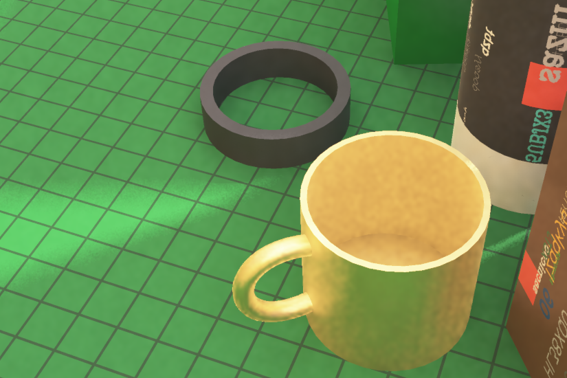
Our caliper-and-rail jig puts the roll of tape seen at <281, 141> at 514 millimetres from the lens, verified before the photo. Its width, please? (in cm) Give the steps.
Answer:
Distance = 51.4 cm, as given
Endpoints: (201, 104), (350, 104)
Span in the image = 350 - 201 = 149 px
Focal length ≈ 860 px
True span = distance · span in the image / focal length = 51.4 · 149 / 860 = 8.9 cm
